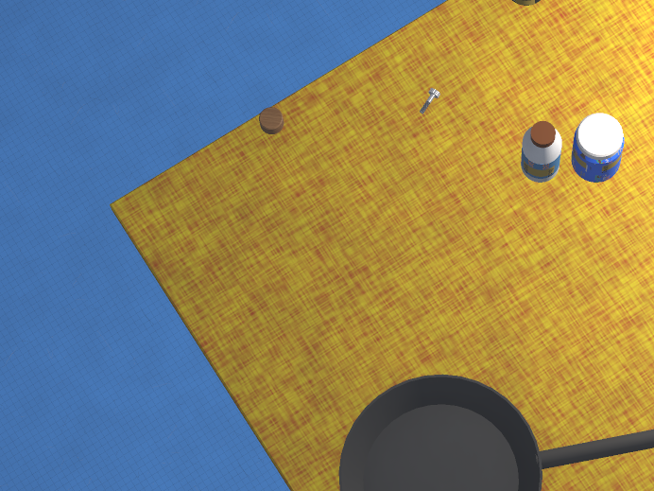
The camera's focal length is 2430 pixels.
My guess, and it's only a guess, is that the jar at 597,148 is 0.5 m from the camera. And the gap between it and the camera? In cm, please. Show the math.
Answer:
True size: about 6.1 cm
Edges: (572, 144), (622, 151)
Size in pixels = sqrt((622 - 572)^2 + (151 - 144)^2) = 50 px
Depth = focal length * true size / size in pixels = 2430 * 6.1 / 50 = 296.5 cm
